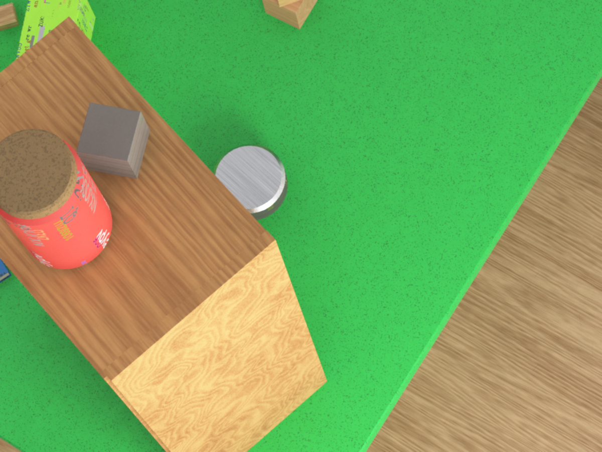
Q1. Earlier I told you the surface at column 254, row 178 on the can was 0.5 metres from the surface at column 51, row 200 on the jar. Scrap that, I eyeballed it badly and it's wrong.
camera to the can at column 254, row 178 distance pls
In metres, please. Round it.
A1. ~2.1 metres.

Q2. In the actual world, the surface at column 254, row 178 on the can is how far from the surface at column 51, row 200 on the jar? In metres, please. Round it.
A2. ~0.7 metres.

